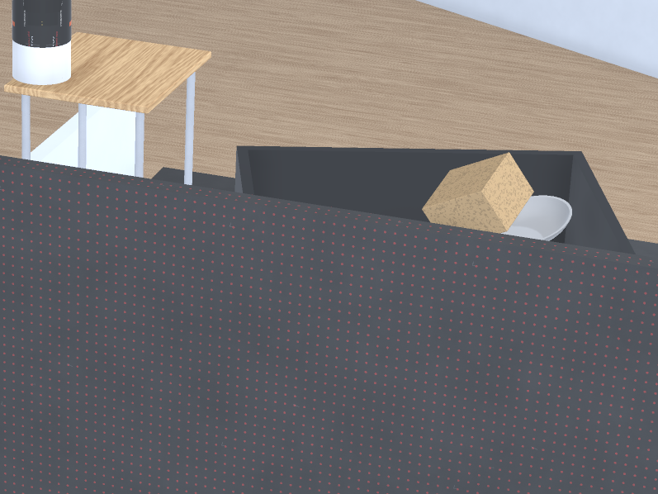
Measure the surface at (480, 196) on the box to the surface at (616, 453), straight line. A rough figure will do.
~0.6 m
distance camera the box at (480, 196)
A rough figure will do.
~2.4 m
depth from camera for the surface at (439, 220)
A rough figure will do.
~2.4 m
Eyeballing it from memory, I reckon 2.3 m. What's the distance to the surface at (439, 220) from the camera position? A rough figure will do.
~2.4 m
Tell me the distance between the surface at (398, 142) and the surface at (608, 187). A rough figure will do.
~0.5 m
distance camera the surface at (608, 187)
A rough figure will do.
~4.7 m
